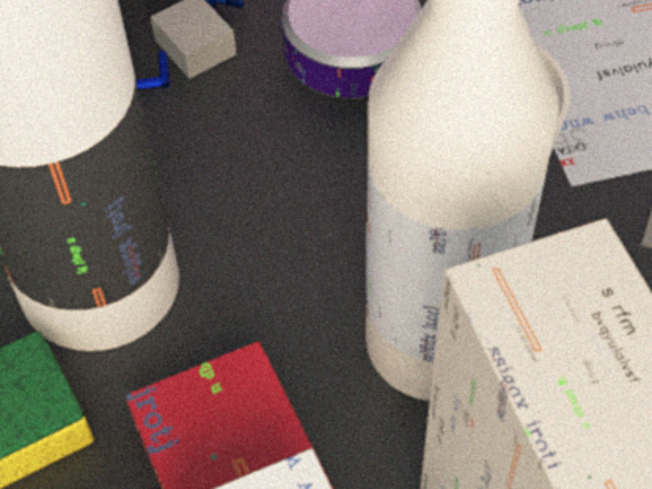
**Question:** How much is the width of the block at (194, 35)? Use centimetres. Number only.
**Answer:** 4.1

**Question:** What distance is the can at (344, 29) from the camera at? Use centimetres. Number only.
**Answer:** 71

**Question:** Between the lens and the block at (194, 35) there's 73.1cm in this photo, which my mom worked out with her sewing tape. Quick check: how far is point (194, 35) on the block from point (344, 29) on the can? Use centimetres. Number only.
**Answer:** 9.5

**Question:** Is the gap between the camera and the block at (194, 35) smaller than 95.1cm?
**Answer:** yes

